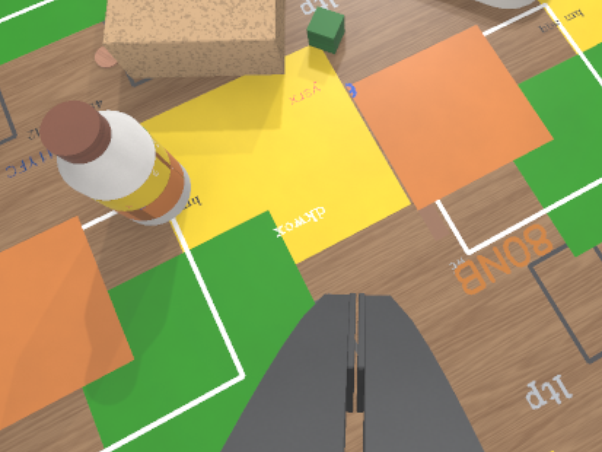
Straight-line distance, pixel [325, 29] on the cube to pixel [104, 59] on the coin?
About 0.171 meters
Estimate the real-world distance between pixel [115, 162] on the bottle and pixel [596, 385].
About 0.324 meters
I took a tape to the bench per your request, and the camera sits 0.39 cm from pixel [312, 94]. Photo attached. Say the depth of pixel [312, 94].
It looks closer to 0.394 meters, so I'd double-check that 0.39 cm.
